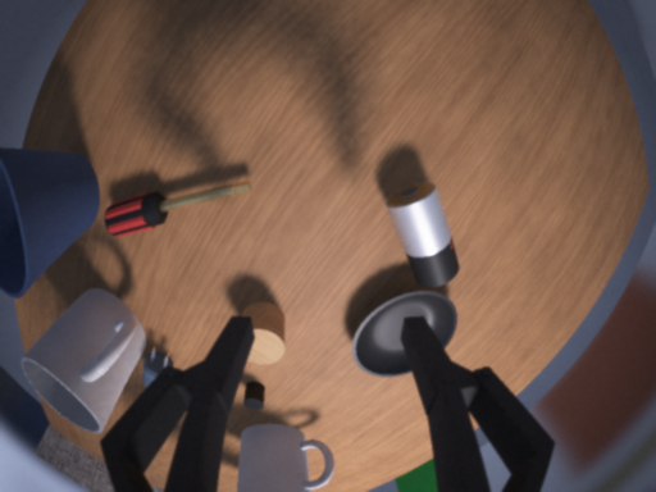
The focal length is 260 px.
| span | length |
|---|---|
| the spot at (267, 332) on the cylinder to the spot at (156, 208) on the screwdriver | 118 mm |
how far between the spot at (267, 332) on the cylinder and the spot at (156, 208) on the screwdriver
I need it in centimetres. I get 11.8 centimetres.
